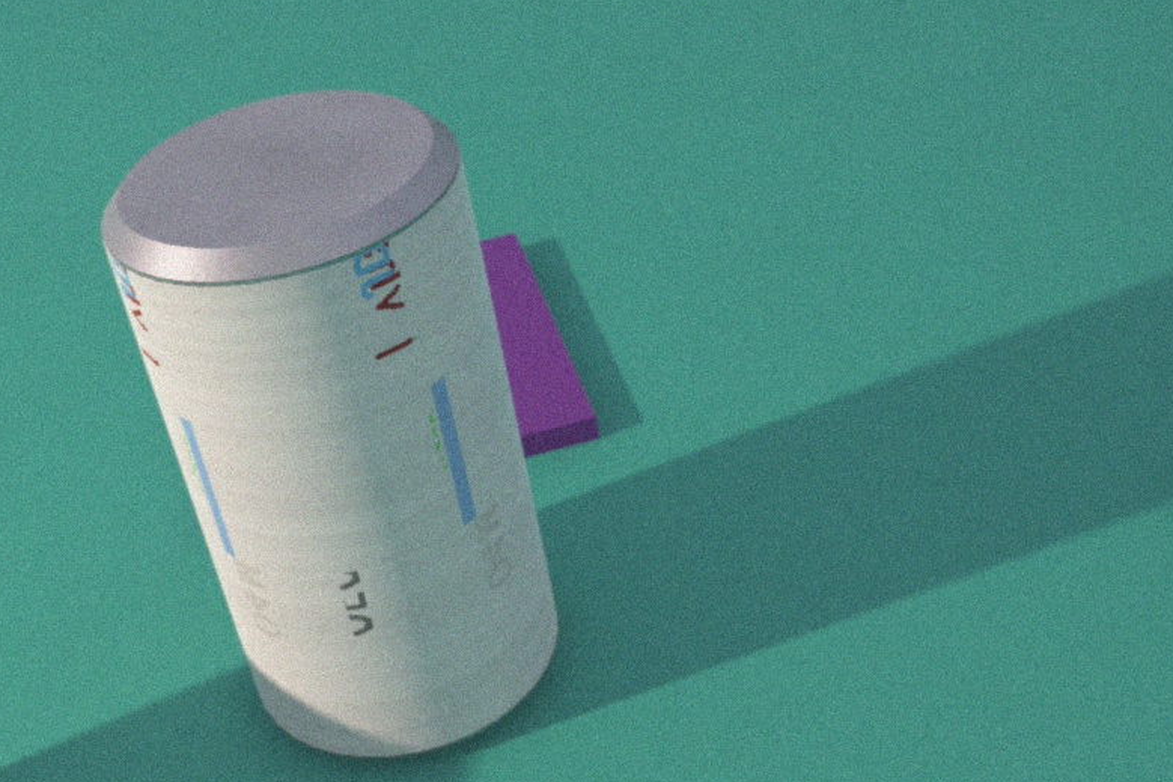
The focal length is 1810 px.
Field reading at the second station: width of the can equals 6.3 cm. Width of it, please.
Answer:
6.3 cm wide.
